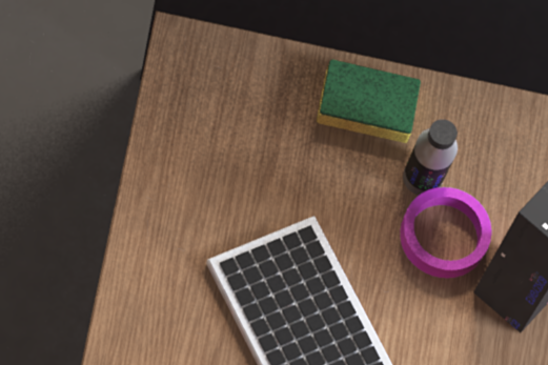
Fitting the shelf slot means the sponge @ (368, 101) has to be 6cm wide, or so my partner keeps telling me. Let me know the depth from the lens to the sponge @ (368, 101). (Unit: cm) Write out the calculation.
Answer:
Physical span ~ 7.5 cm
Opposite edges: (361, 133), (376, 69)
Apparent span = sqrt((376 - 361)**2 + (133 - 69)**2) = 66 px
Focal length ~ 2540 px
Distance = focal length * physical span / apparent span = 2540 * 7.5 / 66 = 288.6 cm
